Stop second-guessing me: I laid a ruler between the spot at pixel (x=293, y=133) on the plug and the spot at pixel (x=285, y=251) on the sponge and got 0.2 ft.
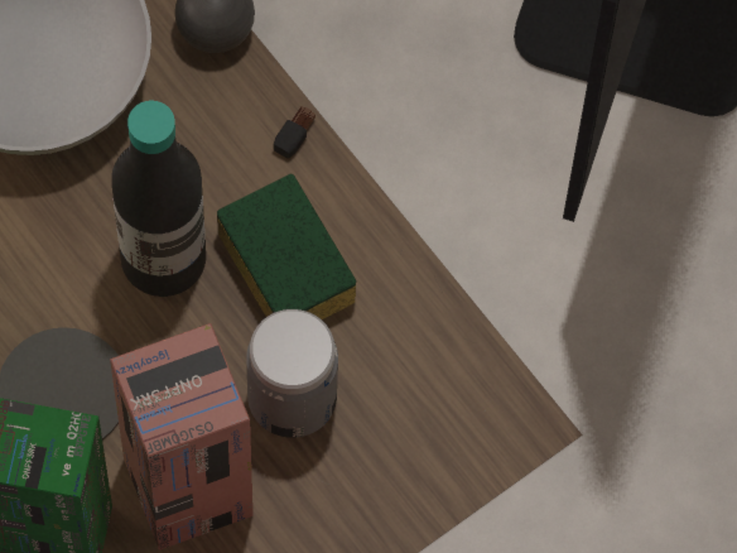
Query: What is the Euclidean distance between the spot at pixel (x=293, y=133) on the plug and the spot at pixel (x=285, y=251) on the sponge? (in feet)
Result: 0.2 ft
